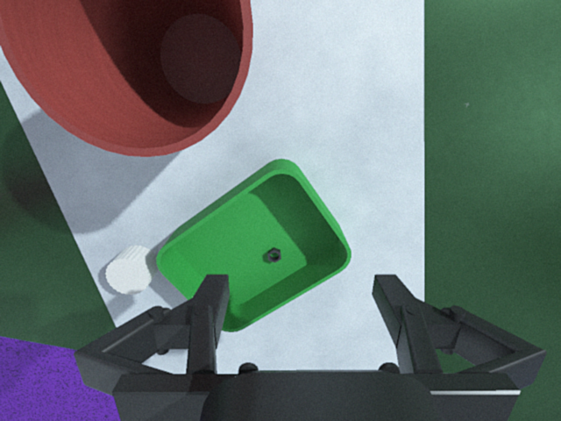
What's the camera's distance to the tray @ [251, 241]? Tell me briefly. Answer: That's 22.7 cm.
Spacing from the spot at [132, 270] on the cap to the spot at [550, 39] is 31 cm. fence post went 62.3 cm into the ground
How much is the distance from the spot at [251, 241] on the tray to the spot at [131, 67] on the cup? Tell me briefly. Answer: Straight line: 13.3 cm.
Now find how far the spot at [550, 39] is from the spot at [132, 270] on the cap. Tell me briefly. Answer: 31 cm
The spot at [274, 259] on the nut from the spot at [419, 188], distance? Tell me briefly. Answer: 11.8 cm
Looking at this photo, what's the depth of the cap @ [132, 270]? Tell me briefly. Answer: Depth: 21.7 cm.
